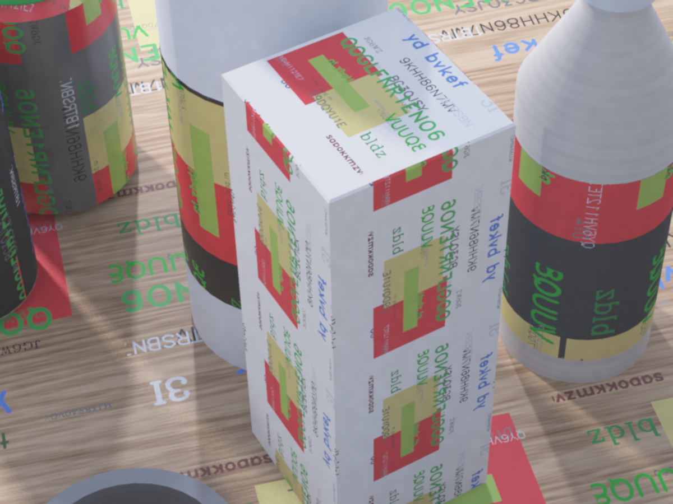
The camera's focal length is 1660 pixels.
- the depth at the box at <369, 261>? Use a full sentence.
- The depth of the box at <369, 261> is 0.543 meters.
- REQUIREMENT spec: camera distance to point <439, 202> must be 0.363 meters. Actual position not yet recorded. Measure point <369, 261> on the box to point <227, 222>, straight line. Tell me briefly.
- Straight-line distance, point <369, 261> on the box to point <227, 222>: 0.128 meters.
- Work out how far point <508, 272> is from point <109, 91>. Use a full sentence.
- The segment joining point <508, 272> and point <109, 91> has a length of 0.201 meters.
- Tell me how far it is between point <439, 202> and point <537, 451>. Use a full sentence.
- The Euclidean distance from point <439, 202> to point <537, 451> measures 0.185 meters.
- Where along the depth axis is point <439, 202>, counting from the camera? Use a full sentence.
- The range from the camera to point <439, 202> is 0.542 meters.
